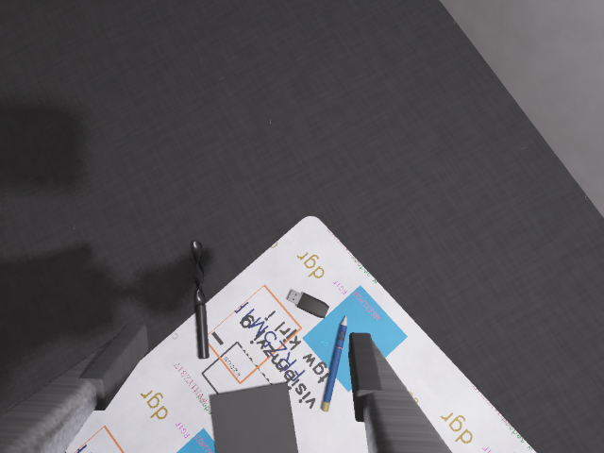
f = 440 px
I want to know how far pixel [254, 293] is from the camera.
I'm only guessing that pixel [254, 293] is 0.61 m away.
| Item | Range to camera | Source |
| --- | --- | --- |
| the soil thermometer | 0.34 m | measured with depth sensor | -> approximately 0.466 m
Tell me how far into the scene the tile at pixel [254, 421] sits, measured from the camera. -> approximately 0.431 m
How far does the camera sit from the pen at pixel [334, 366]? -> approximately 0.438 m
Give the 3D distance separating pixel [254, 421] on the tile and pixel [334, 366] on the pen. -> approximately 0.094 m
